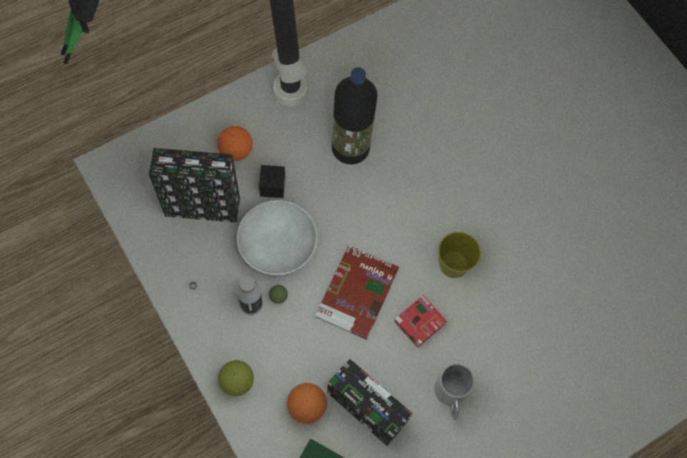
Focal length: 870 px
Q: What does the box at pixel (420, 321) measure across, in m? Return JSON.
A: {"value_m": 0.08}
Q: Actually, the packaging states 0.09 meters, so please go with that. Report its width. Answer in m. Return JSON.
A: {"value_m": 0.09}
